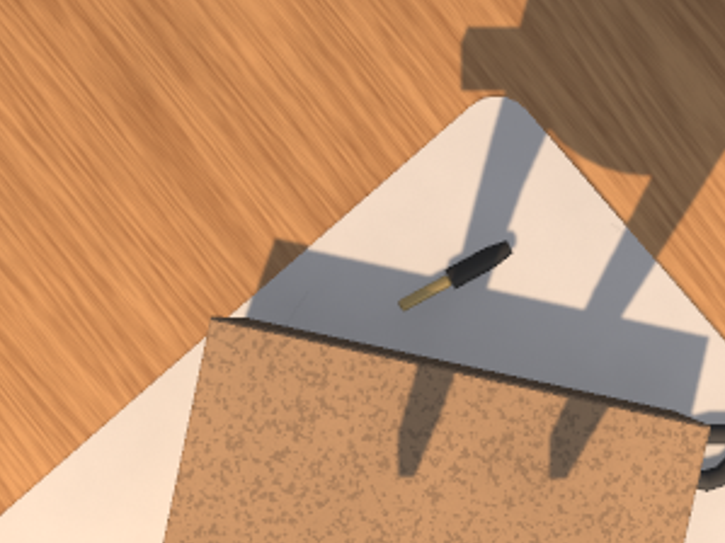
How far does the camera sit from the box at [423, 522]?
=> Approximately 167mm.
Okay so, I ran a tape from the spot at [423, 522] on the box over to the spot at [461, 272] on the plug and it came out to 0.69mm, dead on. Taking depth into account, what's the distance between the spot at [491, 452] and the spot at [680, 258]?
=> approx 91mm
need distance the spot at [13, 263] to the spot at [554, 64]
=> It's about 187mm.
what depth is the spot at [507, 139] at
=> About 201mm from the camera.
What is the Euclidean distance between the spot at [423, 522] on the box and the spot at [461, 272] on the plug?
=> 0.69mm can't be right. It looks like about 75mm.
